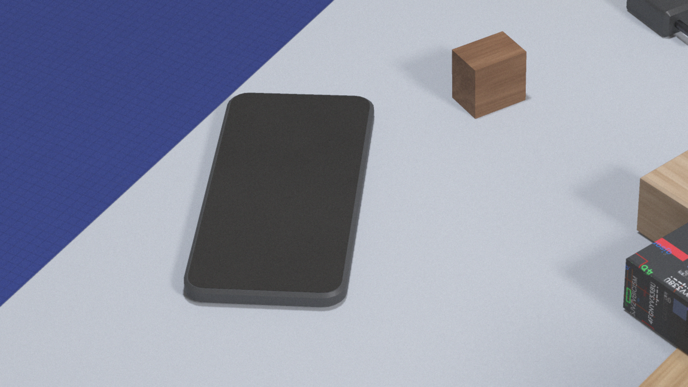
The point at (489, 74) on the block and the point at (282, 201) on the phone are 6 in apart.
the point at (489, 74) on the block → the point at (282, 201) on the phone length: 6 in.
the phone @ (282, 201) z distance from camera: 46 in.
